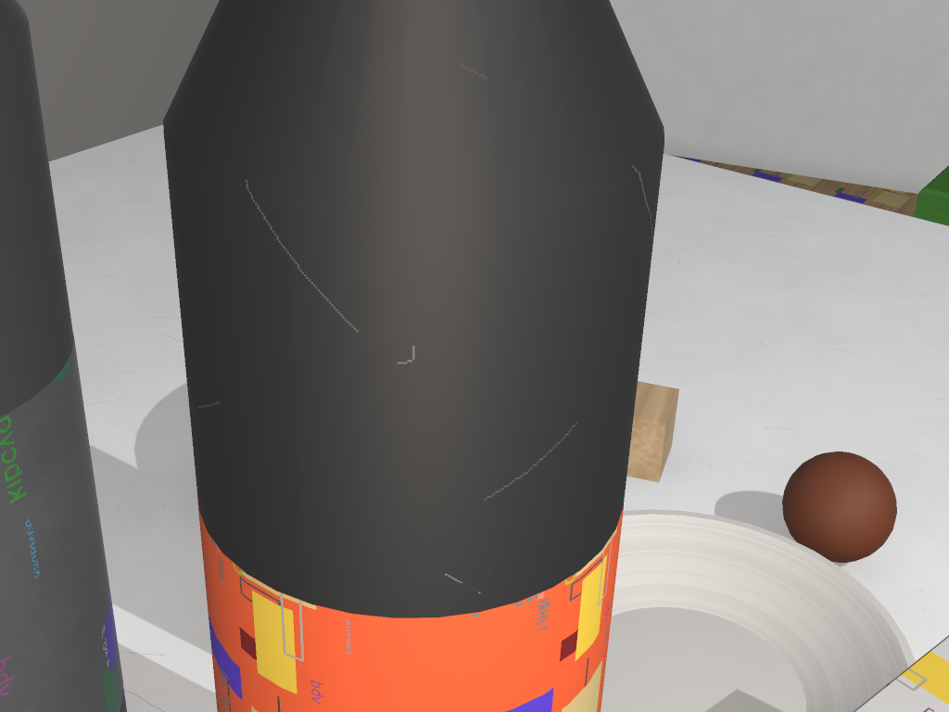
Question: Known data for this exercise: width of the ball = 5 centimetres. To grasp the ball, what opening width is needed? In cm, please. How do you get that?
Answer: Real span ≈ 5.0 cm (from the question)
Answer: 5.0 cm
